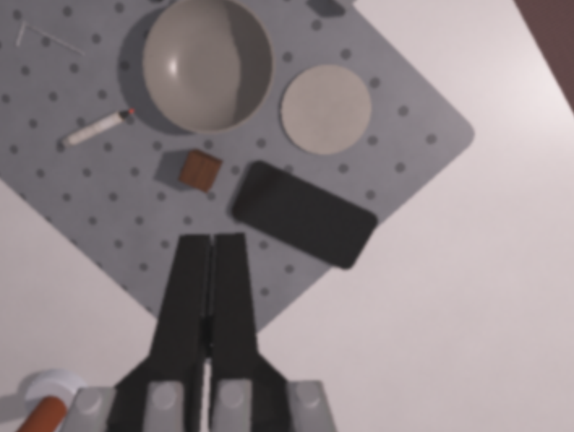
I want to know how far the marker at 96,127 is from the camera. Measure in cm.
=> 38.4
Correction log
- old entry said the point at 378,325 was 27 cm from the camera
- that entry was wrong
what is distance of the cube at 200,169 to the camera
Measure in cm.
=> 37.9
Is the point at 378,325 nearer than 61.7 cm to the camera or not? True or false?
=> True.
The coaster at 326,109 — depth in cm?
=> 39.5
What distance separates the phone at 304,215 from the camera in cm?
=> 42.5
